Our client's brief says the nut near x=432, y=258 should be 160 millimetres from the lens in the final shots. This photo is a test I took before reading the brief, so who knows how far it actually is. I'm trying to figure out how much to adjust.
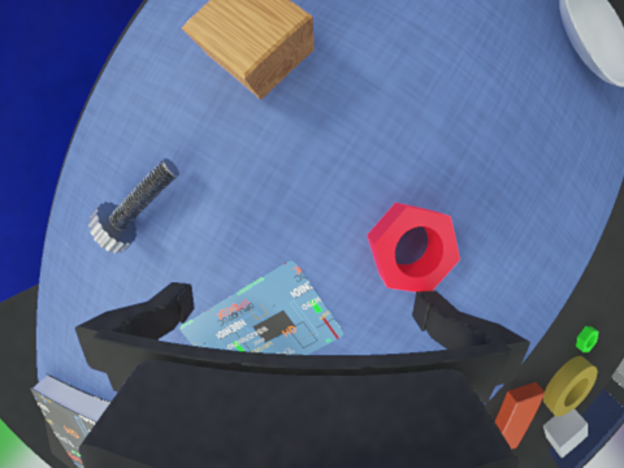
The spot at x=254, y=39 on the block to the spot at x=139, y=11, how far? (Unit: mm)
roughly 111 millimetres
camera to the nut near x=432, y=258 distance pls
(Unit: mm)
roughly 137 millimetres
